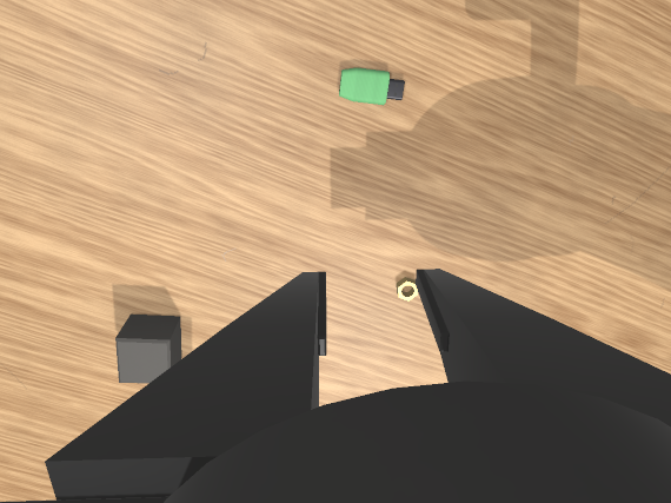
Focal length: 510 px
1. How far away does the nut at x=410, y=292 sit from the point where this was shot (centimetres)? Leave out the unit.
25.4
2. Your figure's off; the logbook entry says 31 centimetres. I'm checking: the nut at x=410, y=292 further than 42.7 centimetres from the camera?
No
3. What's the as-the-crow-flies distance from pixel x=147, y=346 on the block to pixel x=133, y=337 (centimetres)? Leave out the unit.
0.9
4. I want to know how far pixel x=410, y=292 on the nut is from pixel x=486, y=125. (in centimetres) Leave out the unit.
10.6
